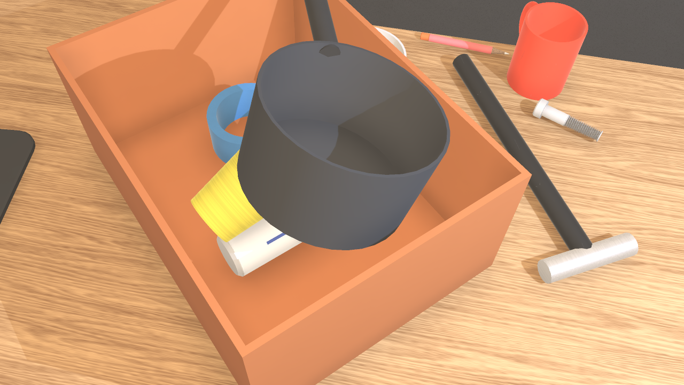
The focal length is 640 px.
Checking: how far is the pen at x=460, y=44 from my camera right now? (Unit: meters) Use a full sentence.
The distance between the lens and the pen at x=460, y=44 is 0.912 metres.
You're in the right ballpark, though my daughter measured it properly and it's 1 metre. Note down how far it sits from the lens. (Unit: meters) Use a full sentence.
Seen from the camera, the pen at x=460, y=44 lies at a depth of 1 metre.
